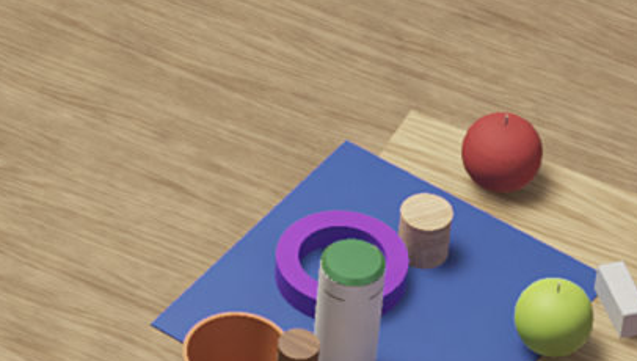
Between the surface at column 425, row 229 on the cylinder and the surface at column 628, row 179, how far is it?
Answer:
4ft
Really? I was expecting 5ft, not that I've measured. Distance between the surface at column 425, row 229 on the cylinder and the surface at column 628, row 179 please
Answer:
4ft
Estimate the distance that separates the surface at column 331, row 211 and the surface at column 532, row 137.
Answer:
0.6ft
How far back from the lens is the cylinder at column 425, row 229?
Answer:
9.5ft
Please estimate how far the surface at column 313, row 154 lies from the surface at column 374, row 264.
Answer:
4.4ft
